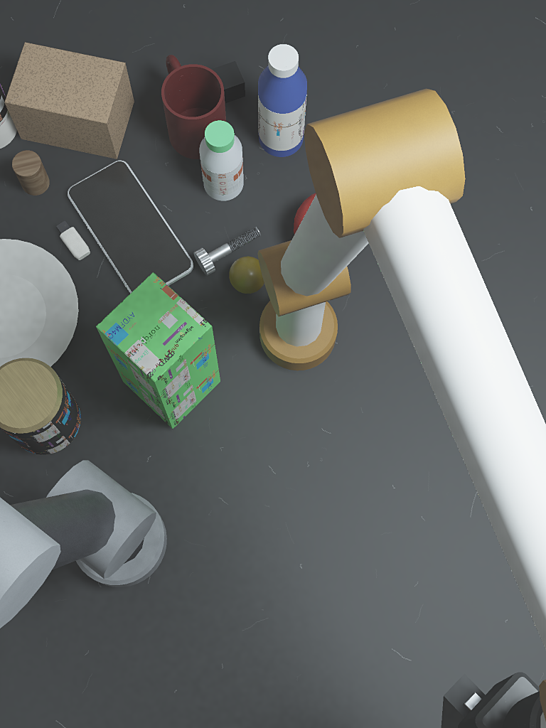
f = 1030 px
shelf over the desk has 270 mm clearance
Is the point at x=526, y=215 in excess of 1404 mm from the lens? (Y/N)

N

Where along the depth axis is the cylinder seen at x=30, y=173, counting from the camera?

1110 mm

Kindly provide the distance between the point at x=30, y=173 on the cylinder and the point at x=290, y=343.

336 mm

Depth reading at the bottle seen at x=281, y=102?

1061 mm

